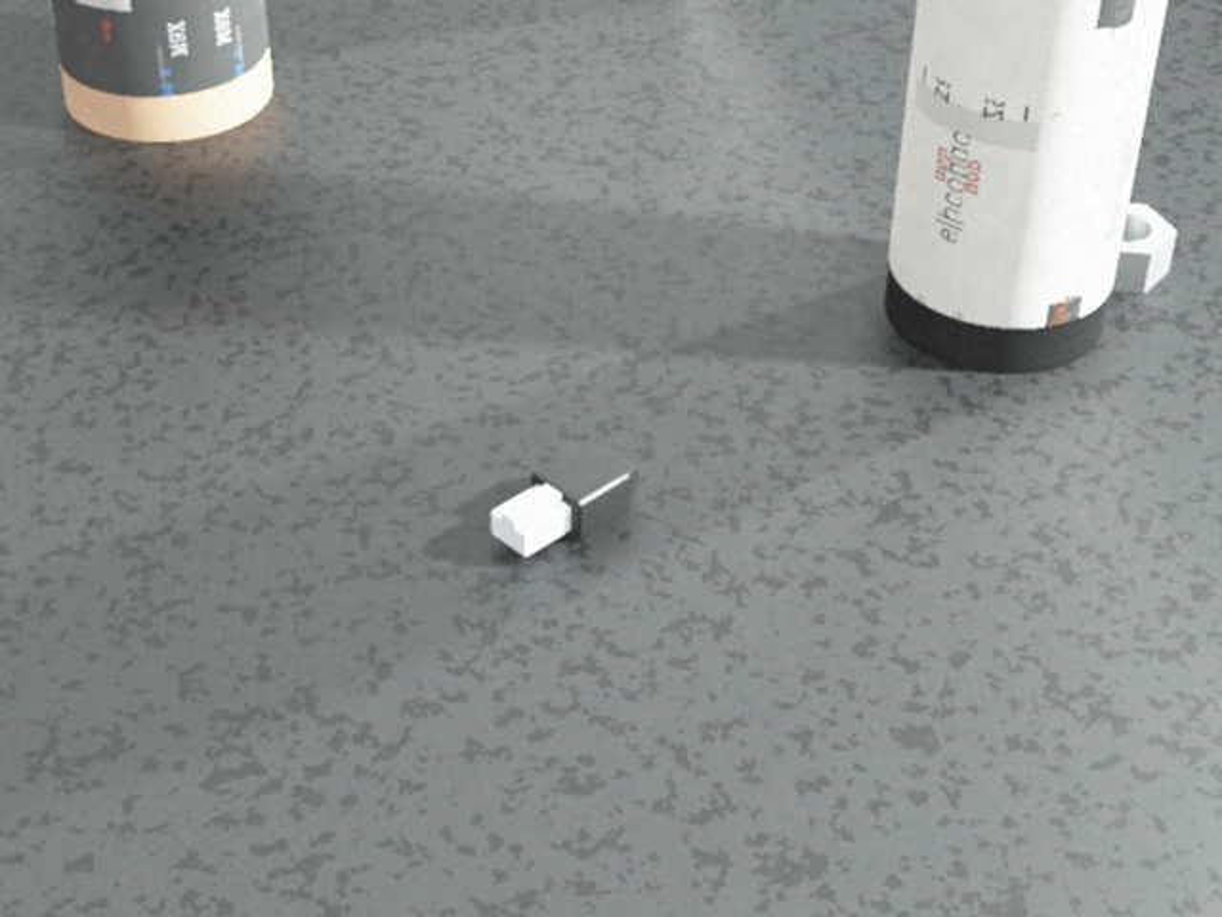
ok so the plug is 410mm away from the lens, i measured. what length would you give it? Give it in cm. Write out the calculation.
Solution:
Distance = 41.0 cm (your figure)
Opposite edges: (501, 539), (630, 461)
Size in the image = sqrt((630 - 501)^2 + (539 - 461)^2) = 151 px
Focal length ≈ 2140 px
Actual size = distance * size in the image / focal length = 41.0 * 151 / 2140 = 2.9 cm
